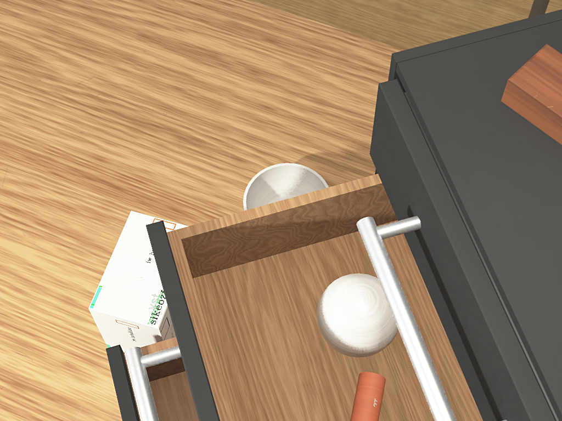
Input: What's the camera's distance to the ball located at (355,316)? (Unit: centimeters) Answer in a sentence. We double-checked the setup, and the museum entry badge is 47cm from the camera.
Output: Along the camera's viewing axis, the ball located at (355,316) is 60.2cm out.
